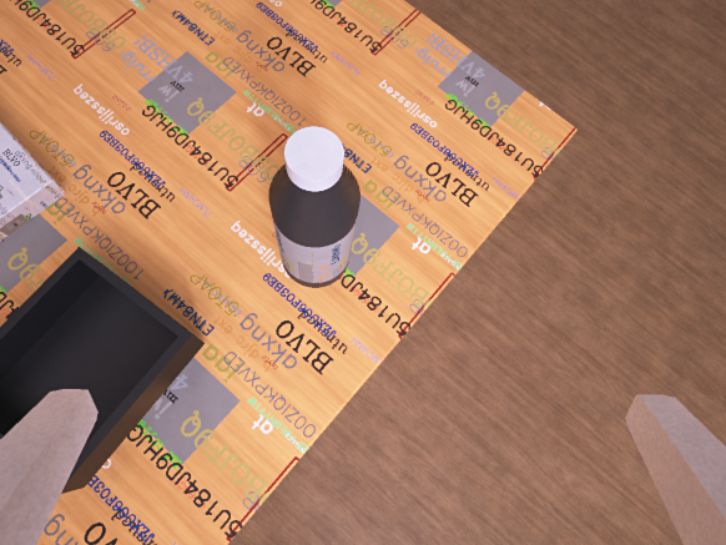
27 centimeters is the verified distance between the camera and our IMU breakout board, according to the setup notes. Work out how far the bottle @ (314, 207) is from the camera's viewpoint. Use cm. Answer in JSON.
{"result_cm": 27.2}
